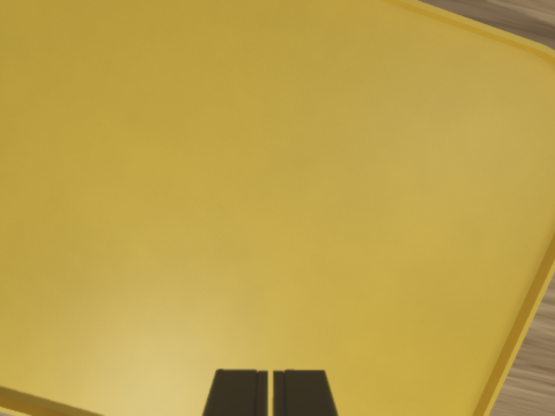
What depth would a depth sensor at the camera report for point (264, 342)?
23.8 centimeters or so.
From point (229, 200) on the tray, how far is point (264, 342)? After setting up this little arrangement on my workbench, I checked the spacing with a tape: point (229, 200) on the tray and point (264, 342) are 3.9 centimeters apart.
The answer is 3.9 centimeters.
